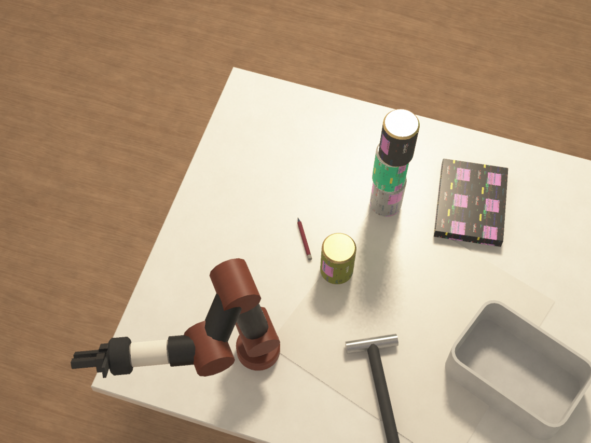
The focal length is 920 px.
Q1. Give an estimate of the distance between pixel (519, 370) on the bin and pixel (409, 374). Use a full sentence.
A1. The vector from pixel (519, 370) on the bin to pixel (409, 374) has a length of 0.23 meters.

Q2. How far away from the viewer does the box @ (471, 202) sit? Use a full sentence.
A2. Seen from the camera, the box @ (471, 202) lies at a depth of 2.11 meters.

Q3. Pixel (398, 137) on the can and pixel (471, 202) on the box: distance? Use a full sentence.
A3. The Euclidean distance from pixel (398, 137) on the can to pixel (471, 202) on the box measures 0.36 meters.

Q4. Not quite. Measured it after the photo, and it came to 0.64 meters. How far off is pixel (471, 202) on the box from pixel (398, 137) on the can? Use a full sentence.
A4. The direct distance between pixel (398, 137) on the can and pixel (471, 202) on the box works out to 0.64 meters.

